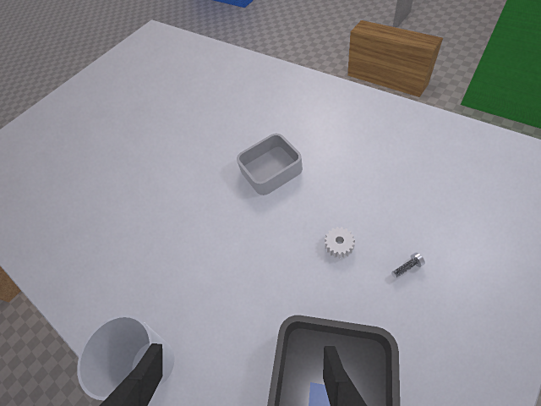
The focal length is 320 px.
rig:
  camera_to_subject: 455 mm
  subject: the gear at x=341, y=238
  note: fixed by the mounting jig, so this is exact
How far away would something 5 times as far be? That would be 2275 mm.
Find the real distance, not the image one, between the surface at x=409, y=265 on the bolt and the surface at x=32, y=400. Measured in 3D, the distance from the surface at x=409, y=265 on the bolt to the surface at x=32, y=400 is 1386 mm.
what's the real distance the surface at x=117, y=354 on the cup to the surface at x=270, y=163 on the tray The Euclidean distance from the surface at x=117, y=354 on the cup to the surface at x=270, y=163 on the tray measures 360 mm.
